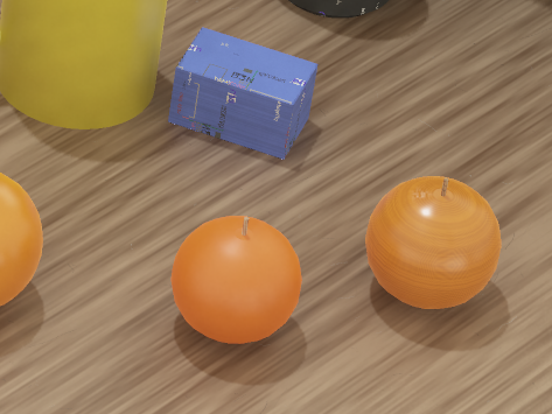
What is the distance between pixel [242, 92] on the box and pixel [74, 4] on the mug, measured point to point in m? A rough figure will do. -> 0.1
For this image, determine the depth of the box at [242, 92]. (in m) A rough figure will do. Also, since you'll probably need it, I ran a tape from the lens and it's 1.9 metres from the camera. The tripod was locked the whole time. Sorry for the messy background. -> 1.9
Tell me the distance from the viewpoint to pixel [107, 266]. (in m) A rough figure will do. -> 1.8
